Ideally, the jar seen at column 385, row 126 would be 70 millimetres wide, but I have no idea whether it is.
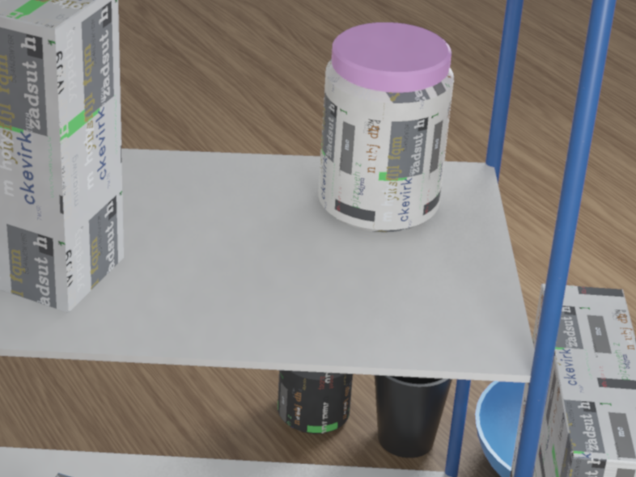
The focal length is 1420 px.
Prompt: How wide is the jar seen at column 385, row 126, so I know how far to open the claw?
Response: 82 millimetres, roughly.

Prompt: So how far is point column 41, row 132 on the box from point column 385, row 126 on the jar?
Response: My estimate is 235 millimetres.

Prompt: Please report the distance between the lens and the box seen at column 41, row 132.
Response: It's roughly 838 millimetres from the lens.

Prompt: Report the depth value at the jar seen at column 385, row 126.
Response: 927 millimetres or so.

